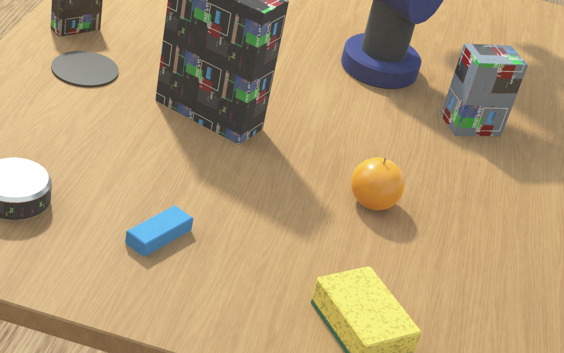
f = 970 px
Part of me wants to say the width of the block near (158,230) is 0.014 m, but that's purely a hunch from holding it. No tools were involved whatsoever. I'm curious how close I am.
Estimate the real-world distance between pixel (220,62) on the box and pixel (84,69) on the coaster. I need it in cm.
Around 24.1 cm.
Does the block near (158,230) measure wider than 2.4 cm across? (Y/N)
Y.
